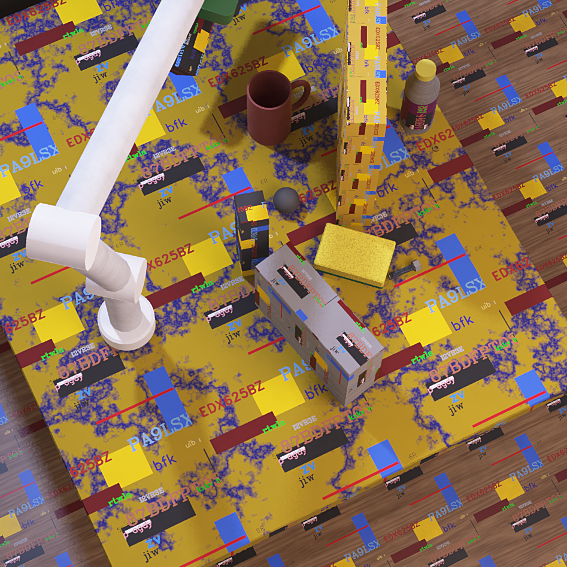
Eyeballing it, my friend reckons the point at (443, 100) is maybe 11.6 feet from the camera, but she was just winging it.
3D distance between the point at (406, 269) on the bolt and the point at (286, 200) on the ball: 0.7 feet
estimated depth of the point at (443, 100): 10.5 feet
